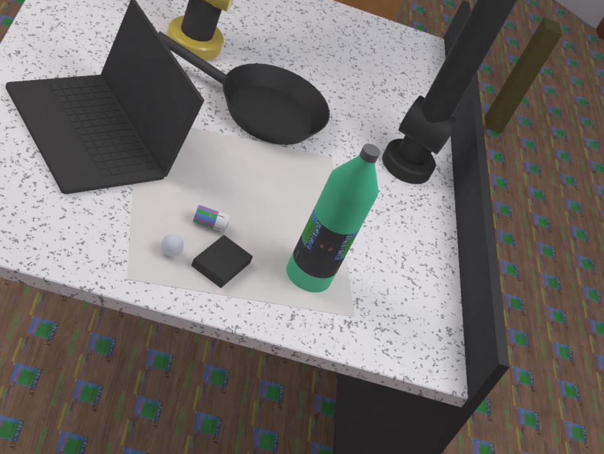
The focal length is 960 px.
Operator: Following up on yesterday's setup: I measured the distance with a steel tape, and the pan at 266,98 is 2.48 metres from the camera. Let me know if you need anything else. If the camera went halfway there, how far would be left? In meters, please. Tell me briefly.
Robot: It works out to 1.24 metres.
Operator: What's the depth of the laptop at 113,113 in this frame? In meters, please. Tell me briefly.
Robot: It's 2.22 metres away.
